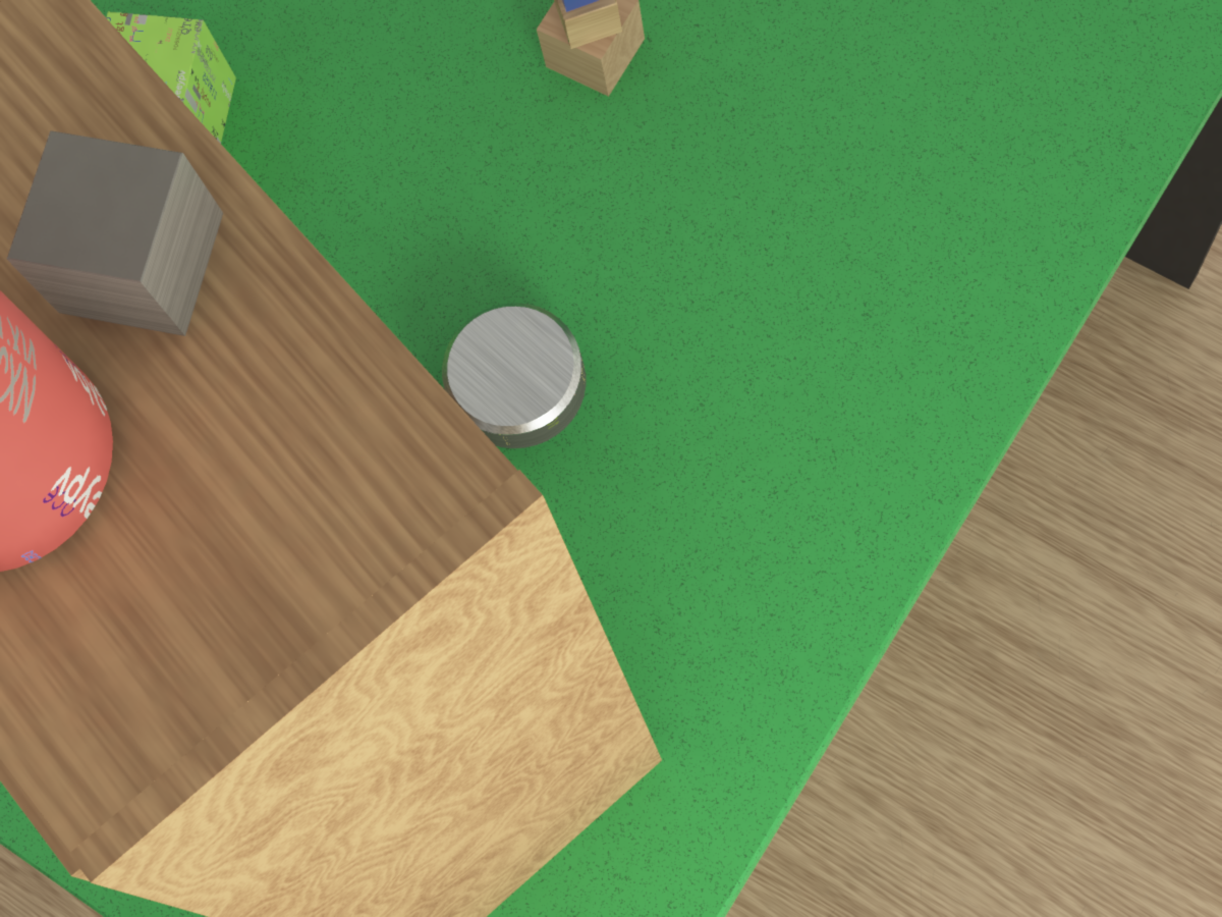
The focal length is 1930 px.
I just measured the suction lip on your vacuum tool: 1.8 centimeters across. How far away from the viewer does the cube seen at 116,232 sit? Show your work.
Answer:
True size ≈ 6.2 cm
Endpoints: (25, 203), (207, 259)
Apparent size = √((207 − 25)² + (259 − 203)²) = 190 px
Depth = focal length × true size ÷ apparent size = 1930 × 6.2 ÷ 190 = 63.0 cm
